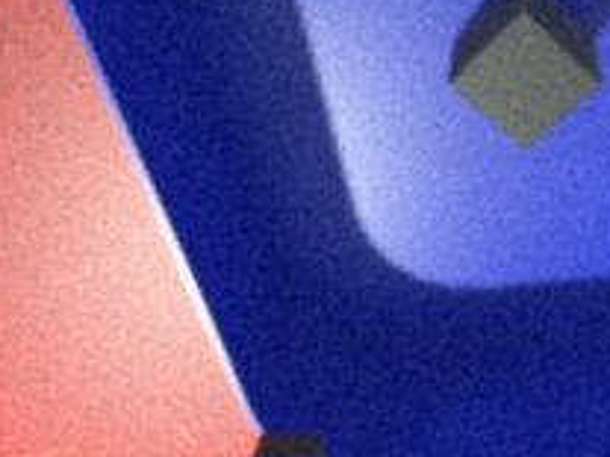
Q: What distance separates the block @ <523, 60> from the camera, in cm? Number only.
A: 24.7
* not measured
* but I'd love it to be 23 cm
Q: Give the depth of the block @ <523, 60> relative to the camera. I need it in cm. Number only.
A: 24.7
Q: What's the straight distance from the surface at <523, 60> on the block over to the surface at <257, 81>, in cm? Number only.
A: 9.8
